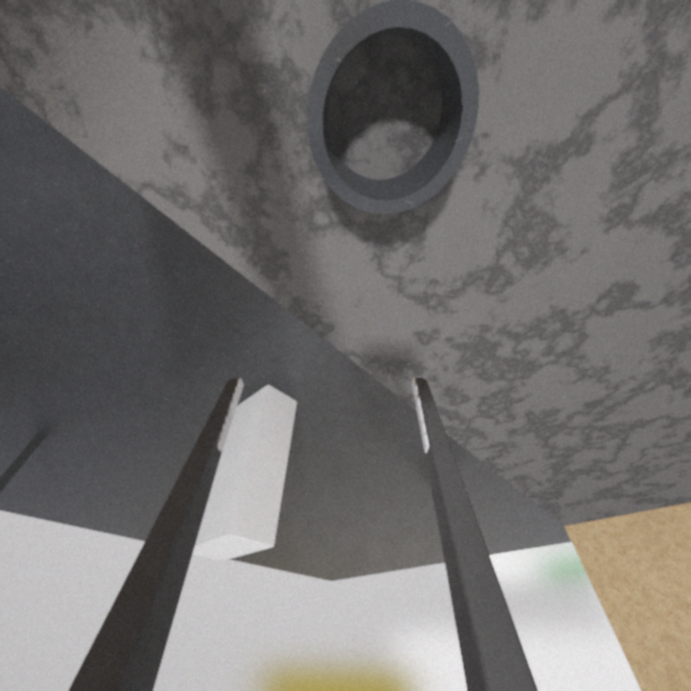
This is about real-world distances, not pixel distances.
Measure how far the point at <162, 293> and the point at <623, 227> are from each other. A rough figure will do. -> 129 cm
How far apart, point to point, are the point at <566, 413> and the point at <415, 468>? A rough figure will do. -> 186 cm
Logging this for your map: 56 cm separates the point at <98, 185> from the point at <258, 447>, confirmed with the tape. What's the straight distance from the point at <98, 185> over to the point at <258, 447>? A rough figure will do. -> 56 cm
